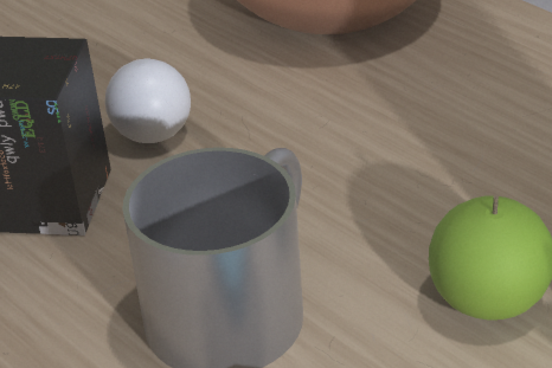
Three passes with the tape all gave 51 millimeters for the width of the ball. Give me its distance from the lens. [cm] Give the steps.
Physical size ≈ 5.1 cm (as stated)
Opposite edges: (106, 101), (190, 101)
Size in pixels = 190 - 106 = 84 px
Focal length ≈ 1160 px
Depth = focal length × physical size / size in pixels = 1160 × 5.1 / 84 = 70.4 cm
